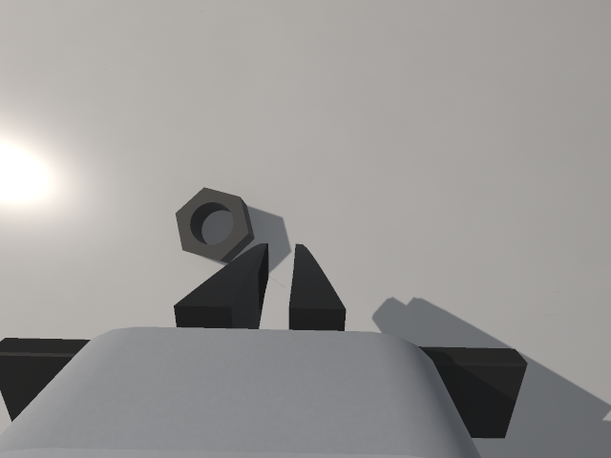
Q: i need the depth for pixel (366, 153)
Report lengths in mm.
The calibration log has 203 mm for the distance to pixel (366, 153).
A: 203 mm.
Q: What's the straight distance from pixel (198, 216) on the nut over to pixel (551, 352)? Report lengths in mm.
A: 207 mm.
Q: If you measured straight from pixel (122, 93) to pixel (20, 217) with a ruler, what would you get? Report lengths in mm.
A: 98 mm.
